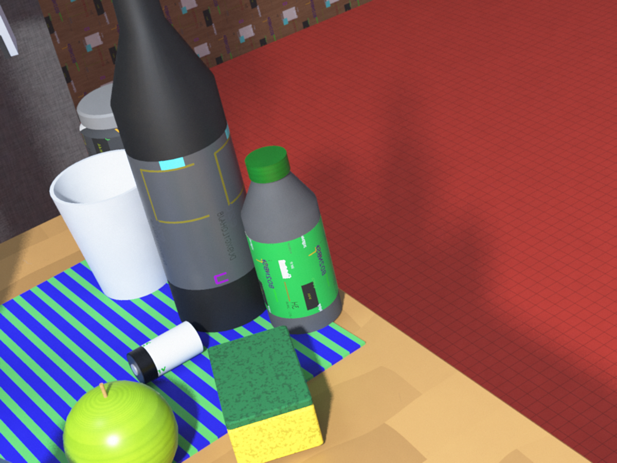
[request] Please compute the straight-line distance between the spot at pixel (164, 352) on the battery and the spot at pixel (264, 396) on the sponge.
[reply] 12.6 cm
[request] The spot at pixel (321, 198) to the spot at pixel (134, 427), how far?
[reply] 216.8 cm
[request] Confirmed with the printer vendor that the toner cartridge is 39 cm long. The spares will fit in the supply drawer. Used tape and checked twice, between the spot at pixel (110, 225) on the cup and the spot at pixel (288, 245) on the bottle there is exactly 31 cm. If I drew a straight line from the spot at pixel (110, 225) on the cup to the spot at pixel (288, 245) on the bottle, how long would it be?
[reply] 31 cm
